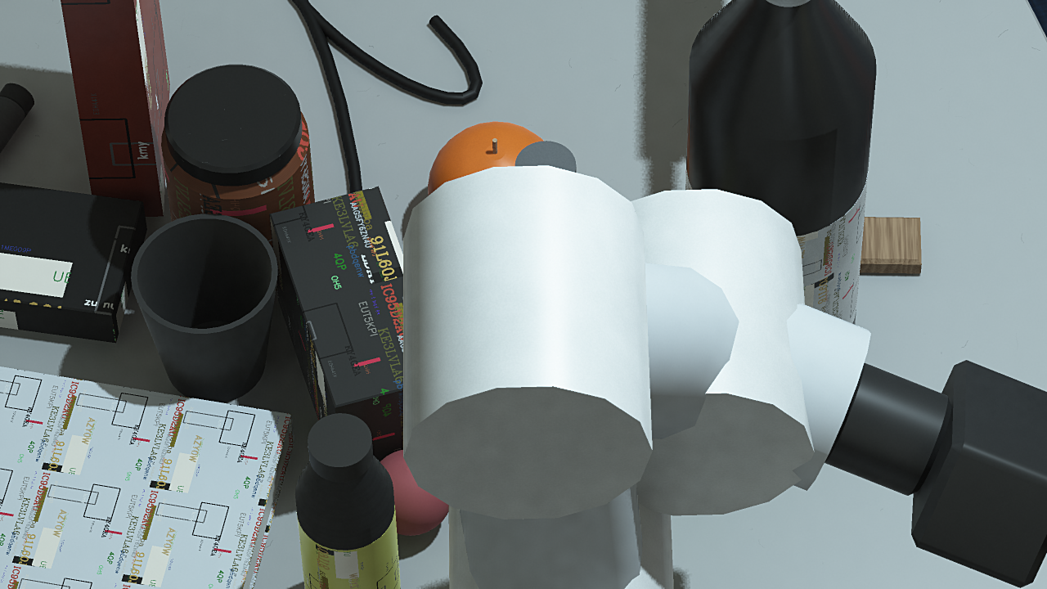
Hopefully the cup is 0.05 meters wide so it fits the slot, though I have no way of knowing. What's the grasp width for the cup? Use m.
about 0.07 meters
